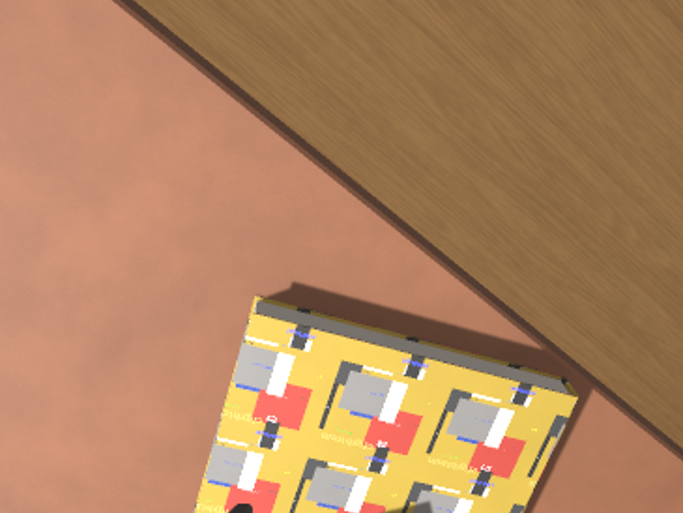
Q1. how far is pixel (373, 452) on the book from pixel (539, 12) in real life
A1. The distance is about 960 millimeters.

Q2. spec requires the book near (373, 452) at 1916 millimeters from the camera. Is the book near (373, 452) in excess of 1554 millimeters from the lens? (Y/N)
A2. N

